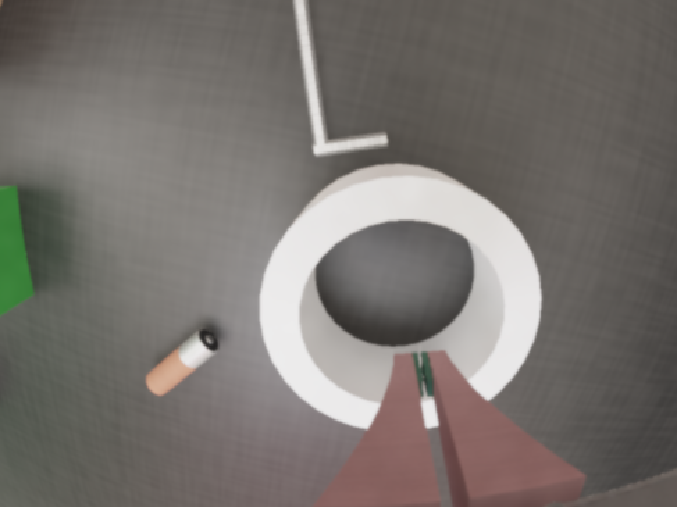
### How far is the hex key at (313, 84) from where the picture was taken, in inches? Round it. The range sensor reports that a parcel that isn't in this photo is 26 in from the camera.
7 in

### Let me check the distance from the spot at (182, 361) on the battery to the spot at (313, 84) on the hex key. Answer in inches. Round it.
6 in

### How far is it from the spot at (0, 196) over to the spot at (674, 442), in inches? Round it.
19 in

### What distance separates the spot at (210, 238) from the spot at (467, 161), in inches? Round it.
5 in

